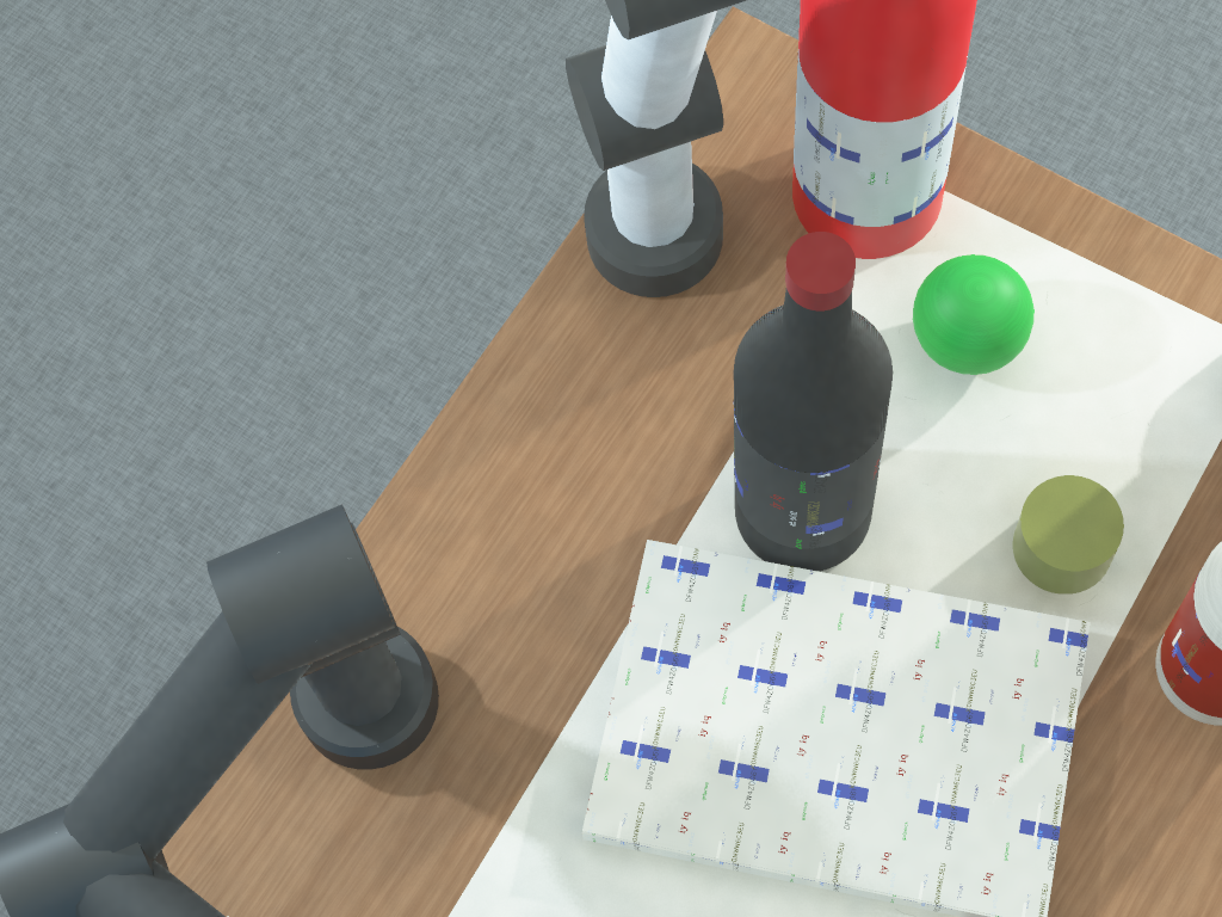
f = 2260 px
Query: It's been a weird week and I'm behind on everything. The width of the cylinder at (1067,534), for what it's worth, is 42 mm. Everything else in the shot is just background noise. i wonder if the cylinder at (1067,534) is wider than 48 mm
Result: no
